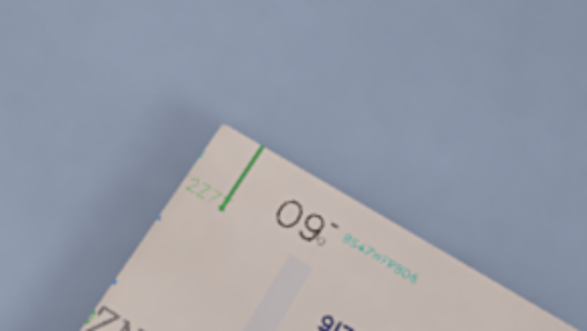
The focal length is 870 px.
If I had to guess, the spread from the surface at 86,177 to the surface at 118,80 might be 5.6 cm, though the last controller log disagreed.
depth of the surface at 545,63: 27.6 cm
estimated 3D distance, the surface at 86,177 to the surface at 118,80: 3.2 cm
